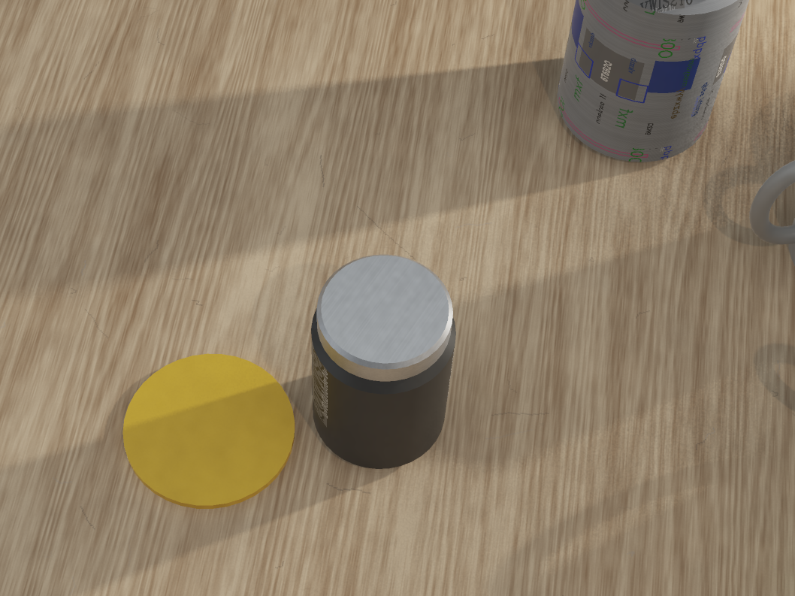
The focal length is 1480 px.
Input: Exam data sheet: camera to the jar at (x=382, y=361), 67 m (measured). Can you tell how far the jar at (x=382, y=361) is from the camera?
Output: It looks closer to 66.8 centimetres, so I'd double-check that 67 m.
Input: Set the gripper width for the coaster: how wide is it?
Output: Around 8.8 centimetres.
